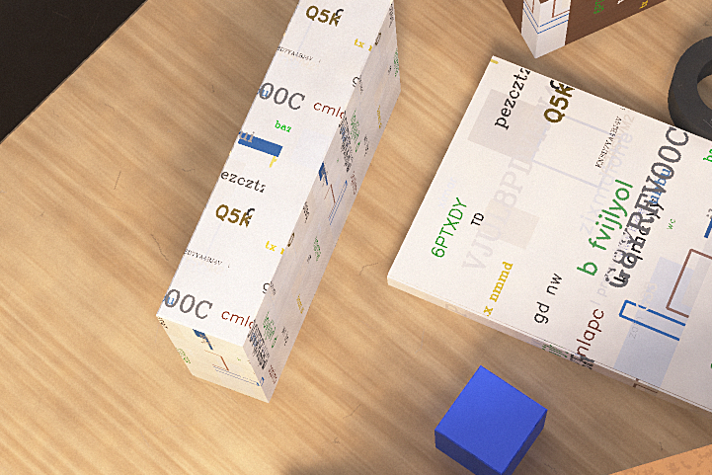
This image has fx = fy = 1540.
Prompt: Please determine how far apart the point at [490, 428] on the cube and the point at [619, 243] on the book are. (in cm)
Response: 11.5

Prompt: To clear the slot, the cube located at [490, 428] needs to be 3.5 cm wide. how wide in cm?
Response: 3.8

